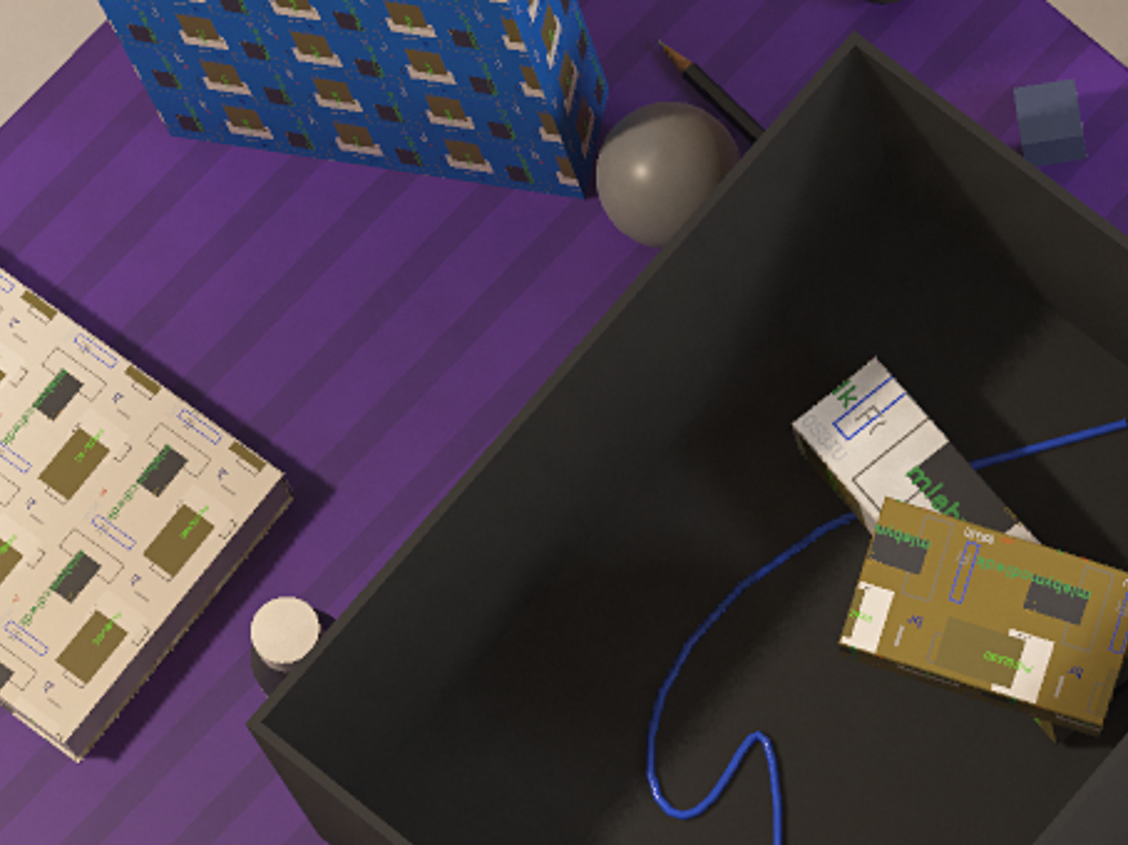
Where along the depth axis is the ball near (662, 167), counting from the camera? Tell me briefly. 294 centimeters from the camera.
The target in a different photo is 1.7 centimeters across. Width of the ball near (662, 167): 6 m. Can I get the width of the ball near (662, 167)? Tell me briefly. Roughly 6 centimeters. The 6 m figure must have the wrong number or unit.
